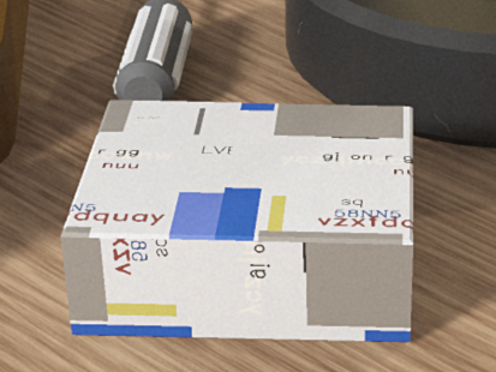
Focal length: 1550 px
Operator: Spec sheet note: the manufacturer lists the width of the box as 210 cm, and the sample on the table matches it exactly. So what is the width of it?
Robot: I think there's been a mix-up: it looks like 7.8 cm, not 210 cm.
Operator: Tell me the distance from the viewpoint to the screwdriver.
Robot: 45.4 cm.
